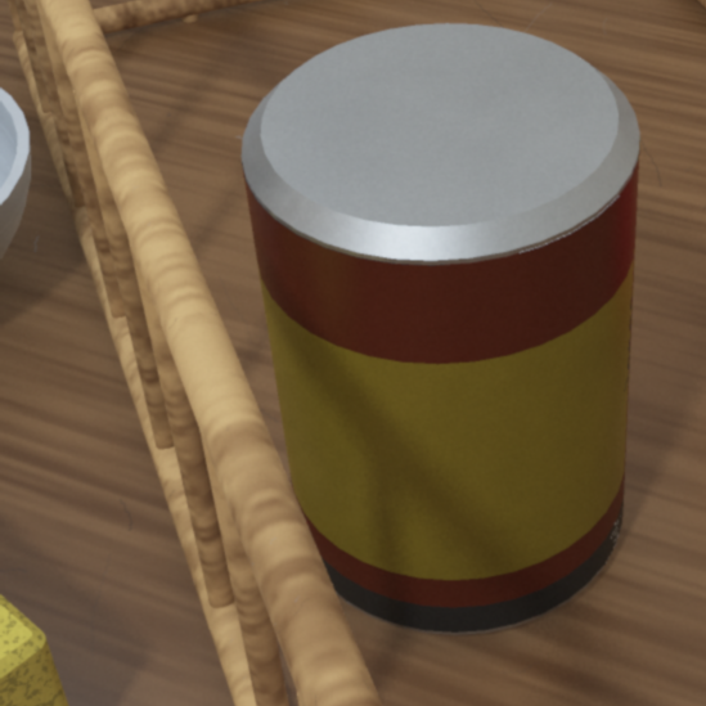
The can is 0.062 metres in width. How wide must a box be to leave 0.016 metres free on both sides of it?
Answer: 0.094 metres
